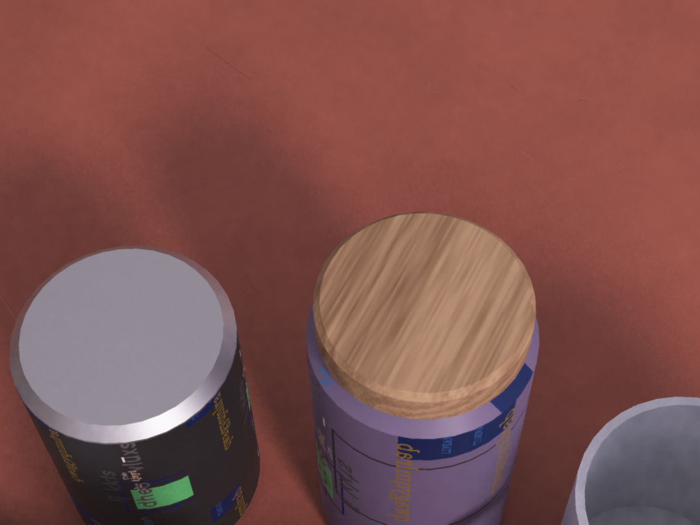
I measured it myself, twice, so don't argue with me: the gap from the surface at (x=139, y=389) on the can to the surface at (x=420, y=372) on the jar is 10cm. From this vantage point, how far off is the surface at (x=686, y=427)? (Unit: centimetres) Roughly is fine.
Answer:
46
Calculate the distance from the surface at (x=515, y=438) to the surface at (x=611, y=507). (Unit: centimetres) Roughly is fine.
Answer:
10
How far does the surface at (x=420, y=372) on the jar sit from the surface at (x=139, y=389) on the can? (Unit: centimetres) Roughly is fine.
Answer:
10
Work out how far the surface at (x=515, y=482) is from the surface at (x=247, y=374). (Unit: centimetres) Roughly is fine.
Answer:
13
